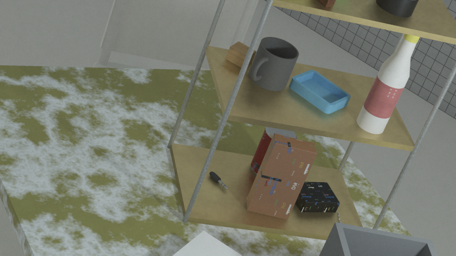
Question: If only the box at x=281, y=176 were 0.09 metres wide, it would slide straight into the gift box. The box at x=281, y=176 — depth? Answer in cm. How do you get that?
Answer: Actual span: about 9.9 cm
Endpoints: (259, 168), (302, 185)
Apparent span = sqrt((302 - 259)^2 + (185 - 168)^2) = 46 px
Focal length: about 1100 px
Distance from the camera = focal length * actual span / apparent span = 1100 * 9.9 / 46 = 236.7 cm
